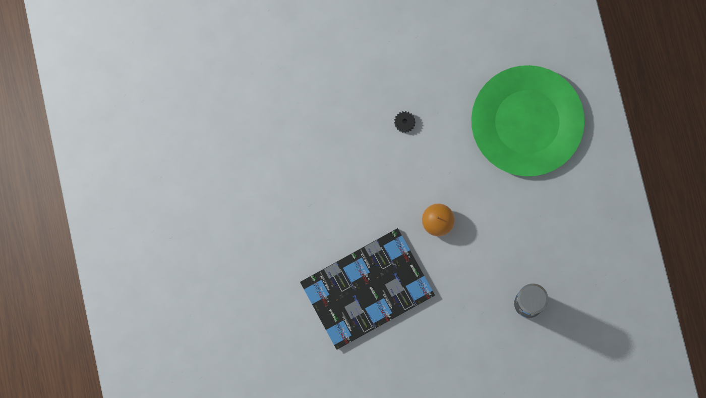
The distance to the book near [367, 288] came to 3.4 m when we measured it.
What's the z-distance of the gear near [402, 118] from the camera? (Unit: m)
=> 3.45 m from the camera.
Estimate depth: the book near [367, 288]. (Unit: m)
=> The answer is 3.4 m.
